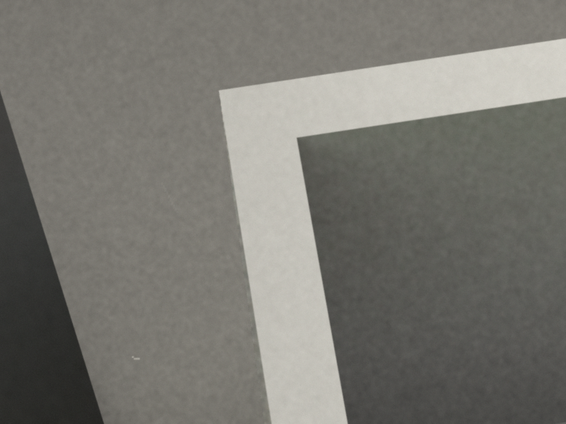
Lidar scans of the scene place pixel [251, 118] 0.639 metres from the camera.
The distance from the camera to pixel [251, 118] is 0.639 metres.
